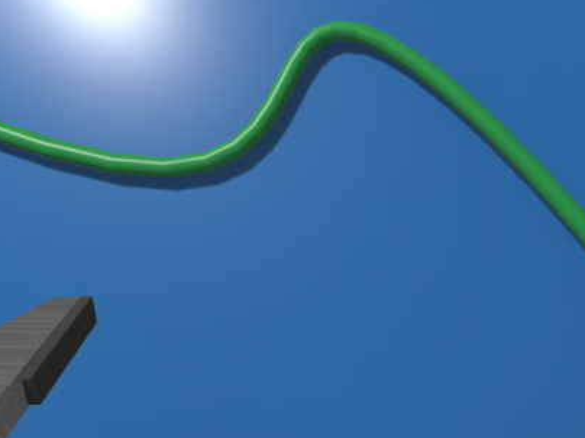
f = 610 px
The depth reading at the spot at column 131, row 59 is 21.2 cm.
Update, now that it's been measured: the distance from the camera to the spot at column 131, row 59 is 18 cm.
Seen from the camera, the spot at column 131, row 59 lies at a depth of 18 cm.
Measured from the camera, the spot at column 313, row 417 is 15.3 cm away.
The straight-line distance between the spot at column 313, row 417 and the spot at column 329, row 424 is 0.4 cm.
